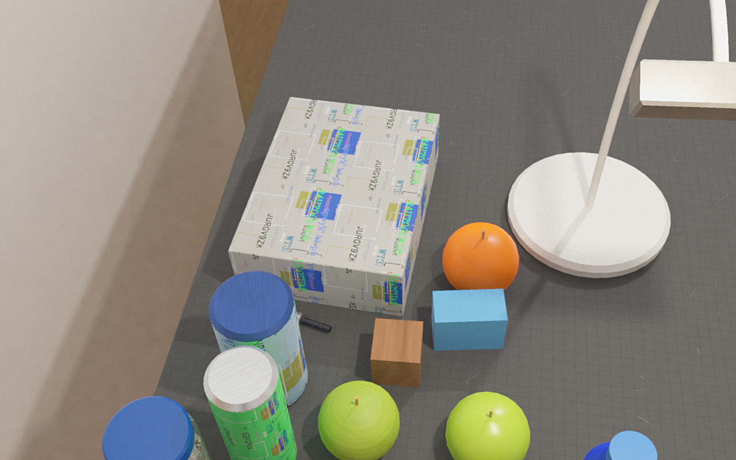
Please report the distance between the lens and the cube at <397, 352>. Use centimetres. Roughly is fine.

The z-distance from the camera to the cube at <397, 352> is 70 centimetres.

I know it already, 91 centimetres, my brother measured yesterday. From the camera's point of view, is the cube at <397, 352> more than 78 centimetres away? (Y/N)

Y

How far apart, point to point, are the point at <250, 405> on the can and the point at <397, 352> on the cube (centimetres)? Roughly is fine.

The direct distance between the point at <250, 405> on the can and the point at <397, 352> on the cube works out to 22 centimetres.

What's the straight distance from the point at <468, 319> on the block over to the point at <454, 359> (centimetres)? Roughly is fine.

Measured point to point, the point at <468, 319> on the block and the point at <454, 359> are 6 centimetres apart.

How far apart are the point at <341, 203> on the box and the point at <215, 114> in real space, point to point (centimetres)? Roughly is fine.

As the crow flies, the point at <341, 203> on the box to the point at <215, 114> is 160 centimetres.

